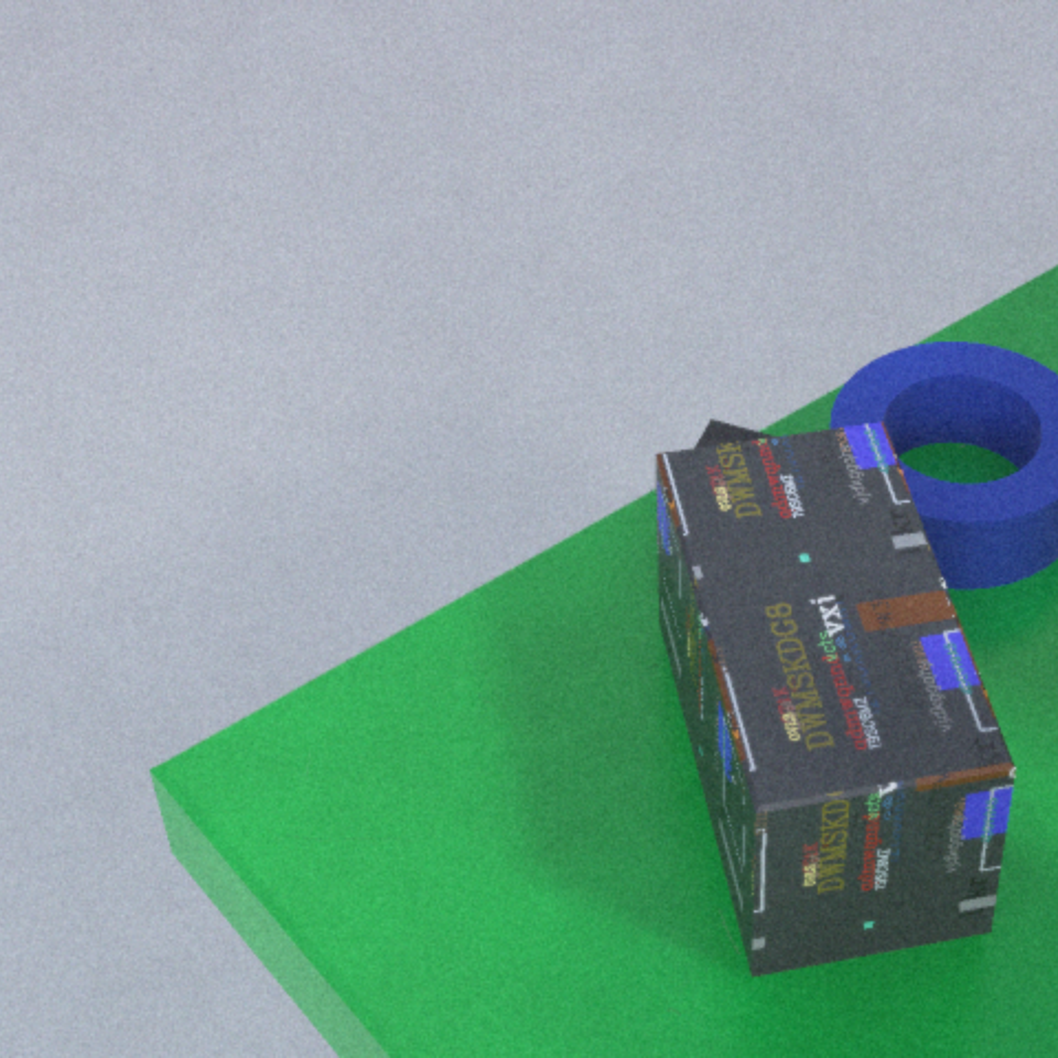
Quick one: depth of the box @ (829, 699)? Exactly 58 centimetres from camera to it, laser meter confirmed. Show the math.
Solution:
Distance from the camera ≈ 58.0 cm (given)
So the depth is 58.0 cm.
